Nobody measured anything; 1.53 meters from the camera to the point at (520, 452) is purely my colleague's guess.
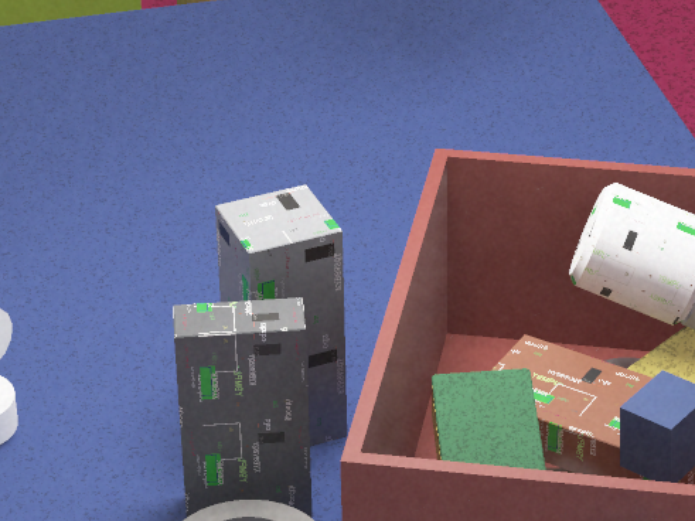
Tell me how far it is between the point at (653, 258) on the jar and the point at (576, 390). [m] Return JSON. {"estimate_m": 0.11}
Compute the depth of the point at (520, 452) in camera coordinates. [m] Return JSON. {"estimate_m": 1.65}
